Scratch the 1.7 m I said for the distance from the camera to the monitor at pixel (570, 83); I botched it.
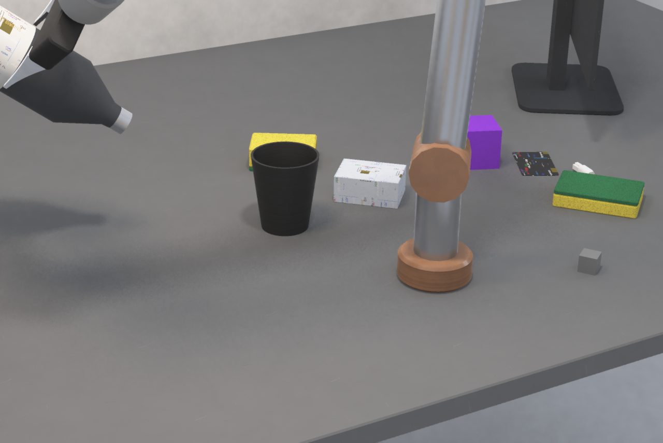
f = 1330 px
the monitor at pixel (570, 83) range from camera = 2.25 m
